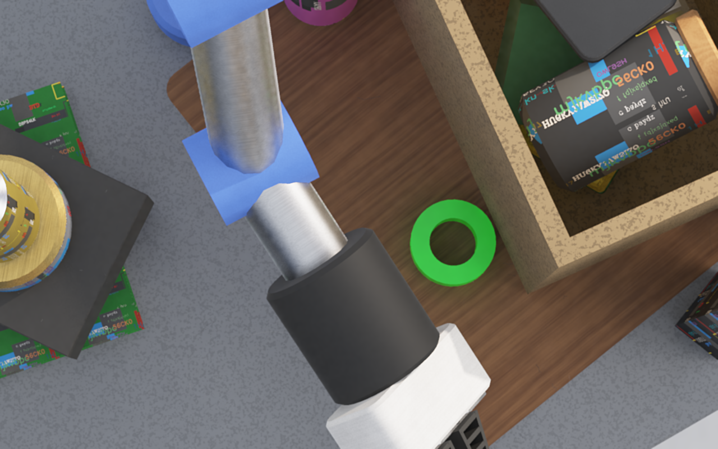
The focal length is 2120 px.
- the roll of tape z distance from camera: 1.41 meters
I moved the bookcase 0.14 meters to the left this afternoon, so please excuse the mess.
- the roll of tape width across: 0.06 meters
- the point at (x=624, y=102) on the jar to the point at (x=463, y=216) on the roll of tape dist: 0.19 meters
